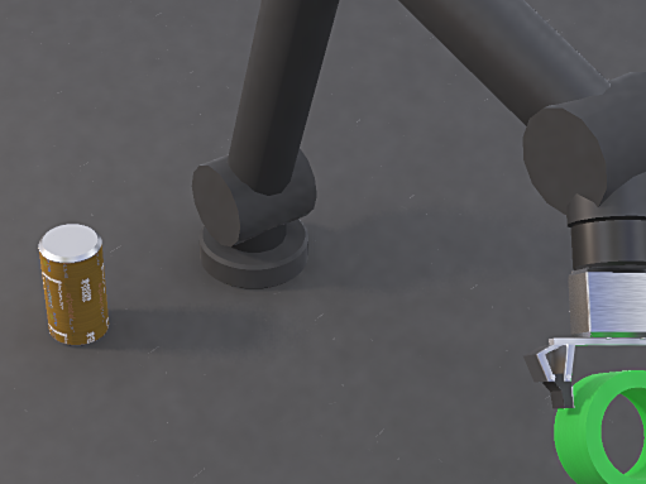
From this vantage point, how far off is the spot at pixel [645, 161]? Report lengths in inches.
44.3 inches
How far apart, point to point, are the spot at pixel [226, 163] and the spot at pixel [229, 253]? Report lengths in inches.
4.4 inches
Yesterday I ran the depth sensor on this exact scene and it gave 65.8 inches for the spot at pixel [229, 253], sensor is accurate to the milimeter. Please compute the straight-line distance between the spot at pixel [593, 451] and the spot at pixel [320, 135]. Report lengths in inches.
34.9 inches
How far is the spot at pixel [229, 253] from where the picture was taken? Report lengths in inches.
65.8 inches
